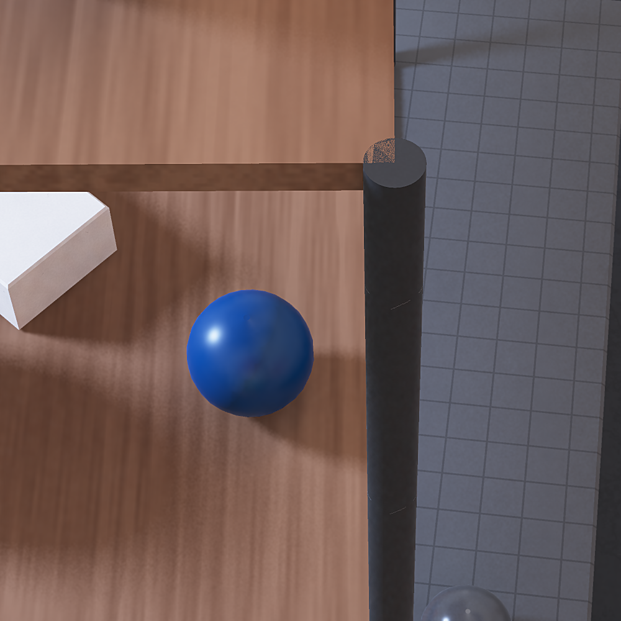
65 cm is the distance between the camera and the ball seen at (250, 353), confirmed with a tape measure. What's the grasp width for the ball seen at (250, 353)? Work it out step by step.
Distance from the camera = 65.0 cm, as given
Edges: (187, 353), (313, 353)
Apparent size = 313 - 187 = 126 px
Focal length ≈ 1960 px
Physical size = distance from the camera · apparent size / focal length = 65.0 · 126 / 1960 = 4.2 cm
